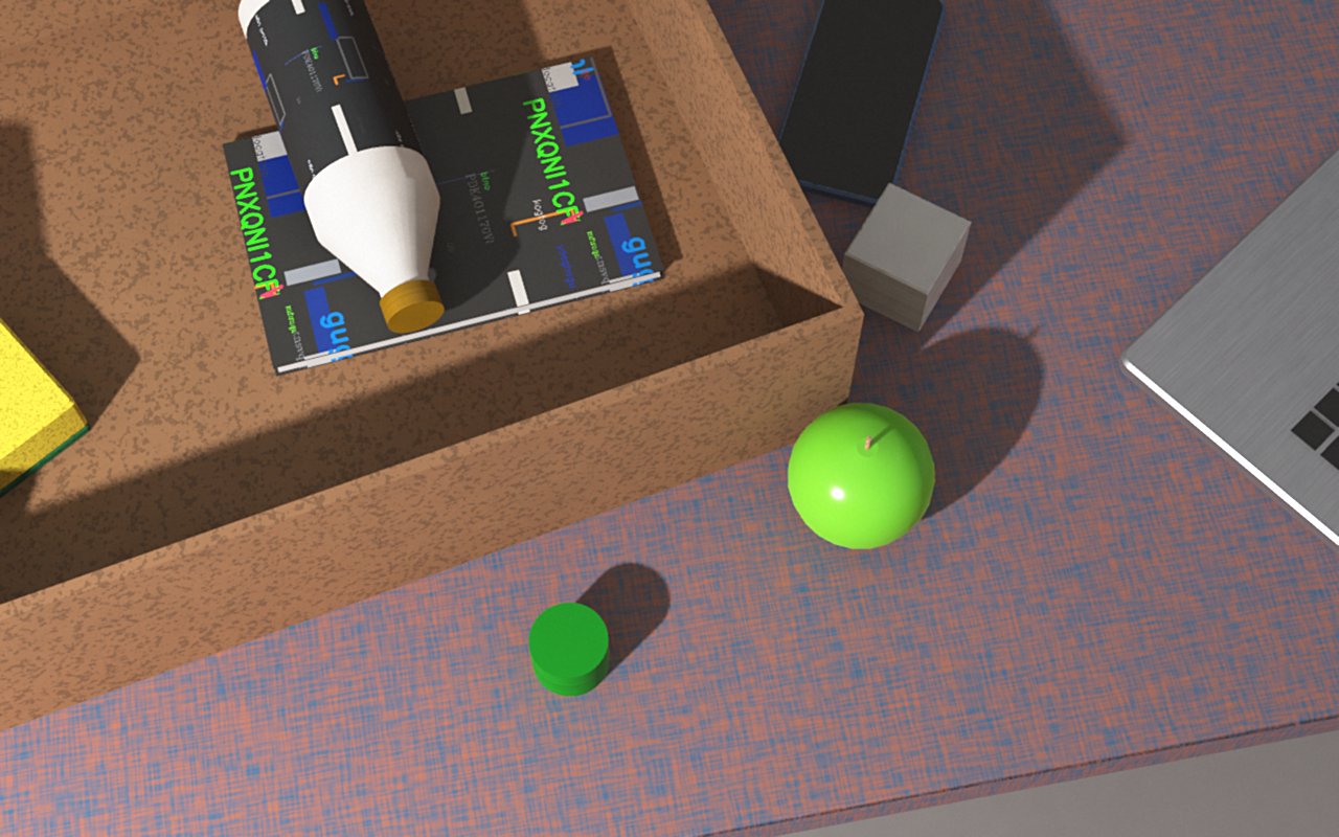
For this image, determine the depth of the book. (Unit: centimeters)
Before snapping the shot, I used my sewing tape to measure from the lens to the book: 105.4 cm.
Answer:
105.4 cm
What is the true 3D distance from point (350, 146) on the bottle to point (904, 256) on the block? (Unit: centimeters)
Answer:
28.9 cm
